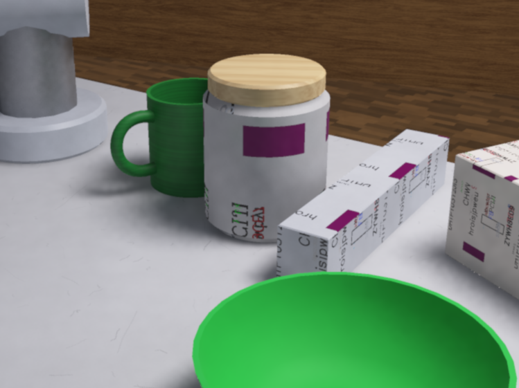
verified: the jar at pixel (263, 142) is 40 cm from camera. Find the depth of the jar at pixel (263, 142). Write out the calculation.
Distance ≈ 40.0 cm (from the question)
No estimate is needed, so the answer is 40.0 cm.
